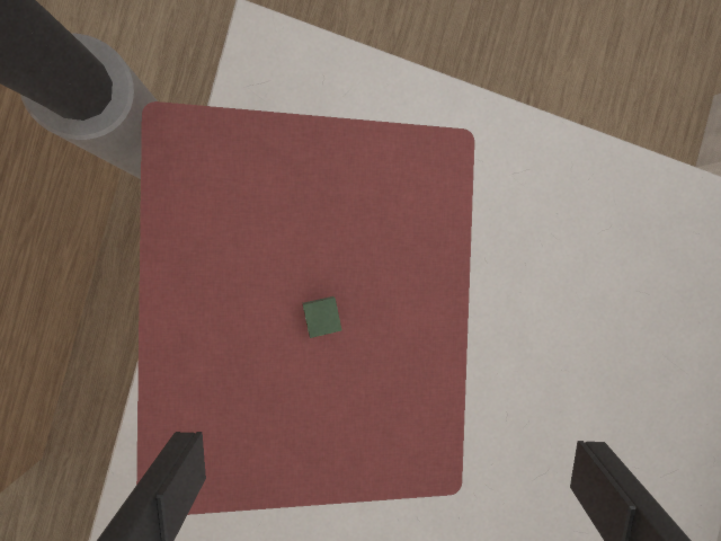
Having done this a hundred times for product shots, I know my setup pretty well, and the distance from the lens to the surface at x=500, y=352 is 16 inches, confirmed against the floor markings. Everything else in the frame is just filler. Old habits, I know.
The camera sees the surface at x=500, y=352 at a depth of 16 inches.
